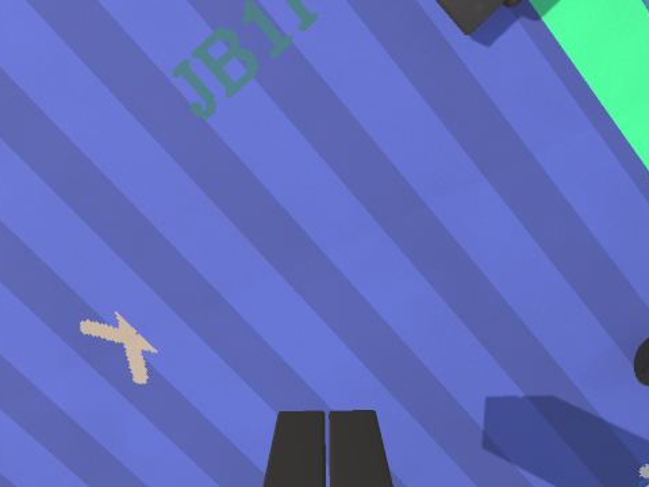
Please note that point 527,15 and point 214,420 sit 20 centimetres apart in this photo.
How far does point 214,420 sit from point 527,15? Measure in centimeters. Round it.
20
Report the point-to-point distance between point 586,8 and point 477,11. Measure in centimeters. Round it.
4
